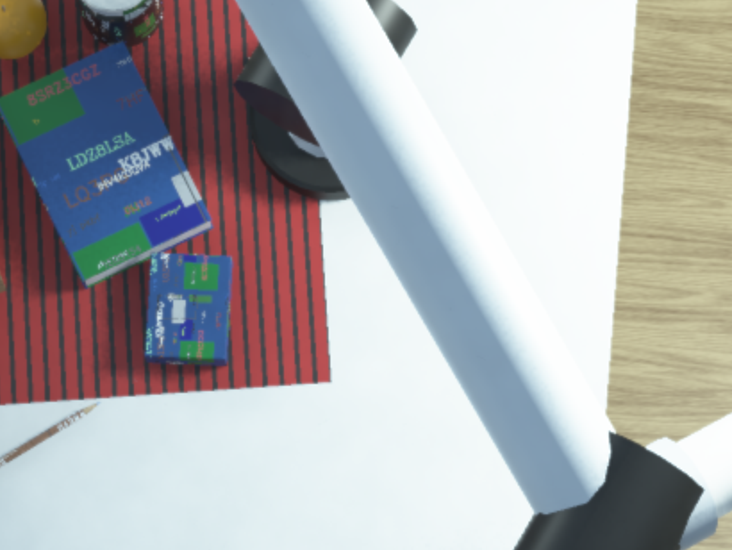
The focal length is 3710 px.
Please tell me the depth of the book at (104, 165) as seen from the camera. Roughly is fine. 3.2 m
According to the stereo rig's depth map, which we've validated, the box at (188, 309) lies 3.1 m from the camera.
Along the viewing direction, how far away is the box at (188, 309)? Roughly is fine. 3.1 m
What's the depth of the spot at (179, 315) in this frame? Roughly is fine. 3.1 m
